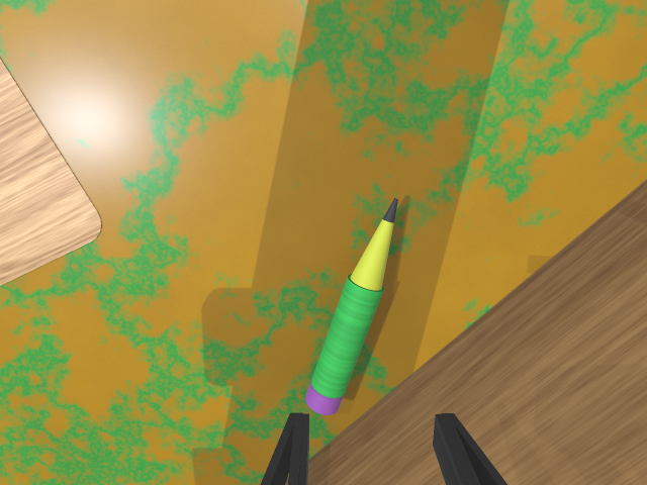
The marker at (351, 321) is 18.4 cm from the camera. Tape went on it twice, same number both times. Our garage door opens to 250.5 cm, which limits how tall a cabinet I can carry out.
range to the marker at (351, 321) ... 18.4 cm.
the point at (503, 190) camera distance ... 18.4 cm.
